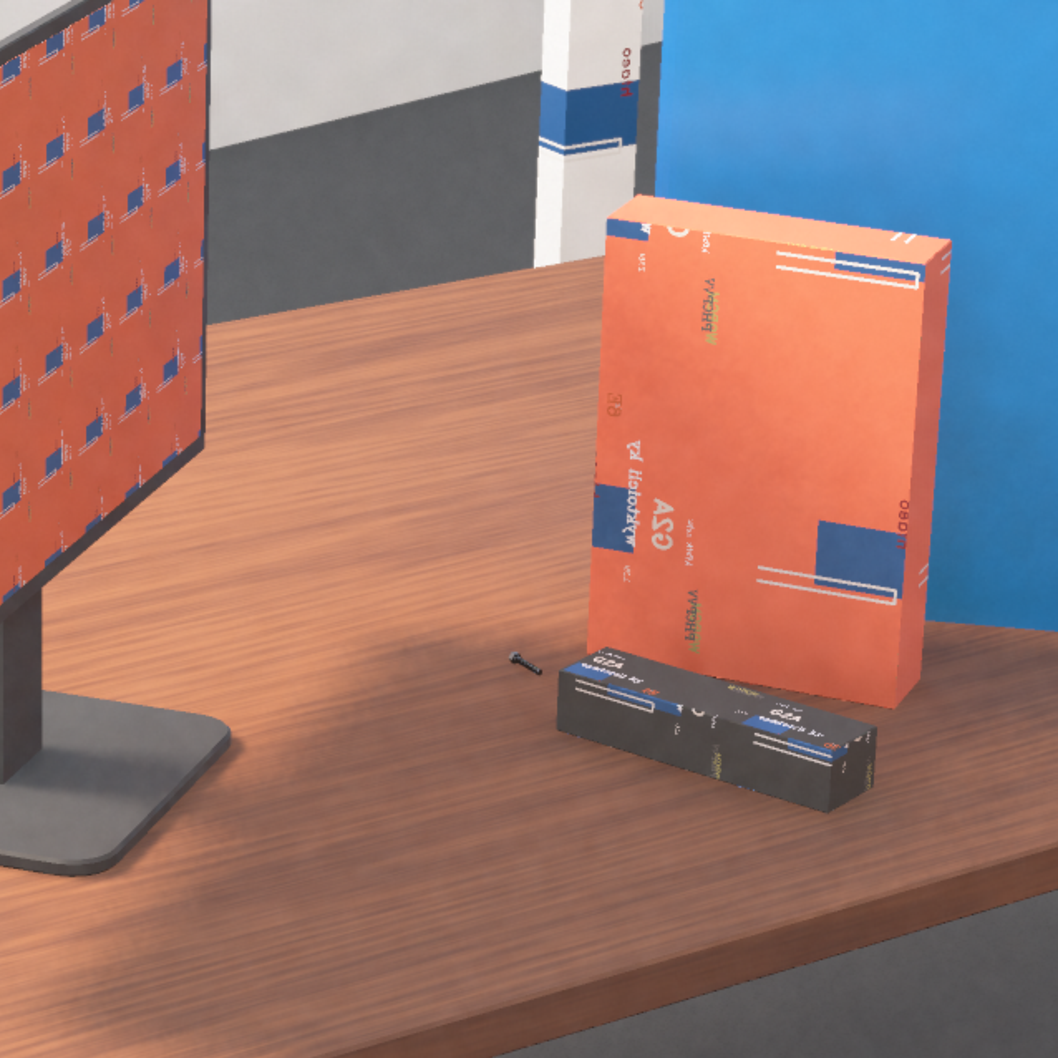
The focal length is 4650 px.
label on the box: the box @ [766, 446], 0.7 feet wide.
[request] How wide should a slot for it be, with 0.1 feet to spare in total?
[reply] 0.8 feet
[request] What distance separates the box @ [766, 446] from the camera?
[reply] 9.5 feet
